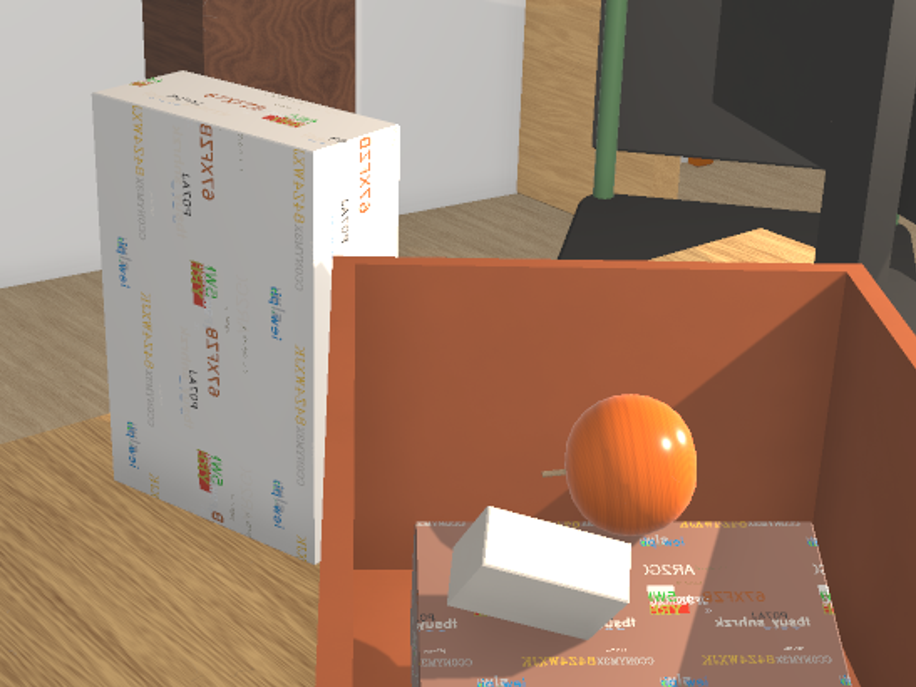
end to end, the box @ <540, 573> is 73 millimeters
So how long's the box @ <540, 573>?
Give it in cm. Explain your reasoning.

True size = 7.3 cm (as stated)
No estimate is needed, so the answer is 7.3 cm.
